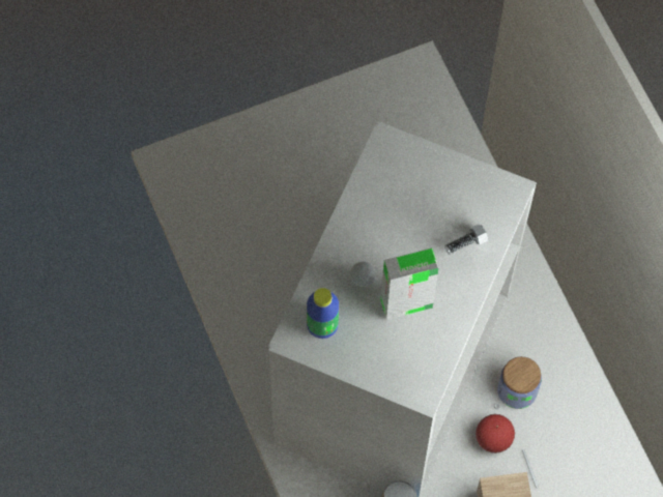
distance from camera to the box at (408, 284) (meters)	3.15
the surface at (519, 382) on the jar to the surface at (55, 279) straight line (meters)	1.63
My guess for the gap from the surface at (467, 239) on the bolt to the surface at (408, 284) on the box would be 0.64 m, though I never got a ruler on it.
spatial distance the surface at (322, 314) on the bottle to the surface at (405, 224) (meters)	0.28
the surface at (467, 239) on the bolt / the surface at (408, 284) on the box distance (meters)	0.21
